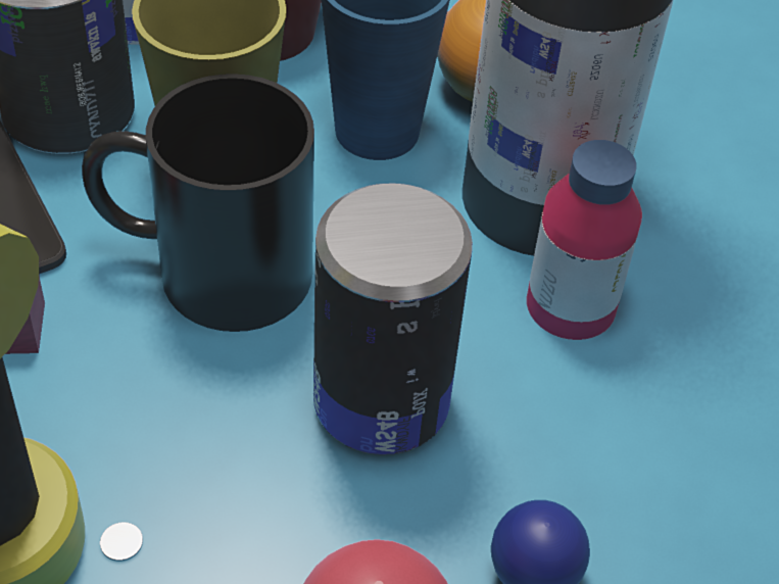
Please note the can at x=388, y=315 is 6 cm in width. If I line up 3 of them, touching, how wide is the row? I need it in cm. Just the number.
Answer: 18
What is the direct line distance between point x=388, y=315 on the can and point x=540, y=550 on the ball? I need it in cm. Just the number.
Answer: 11.1
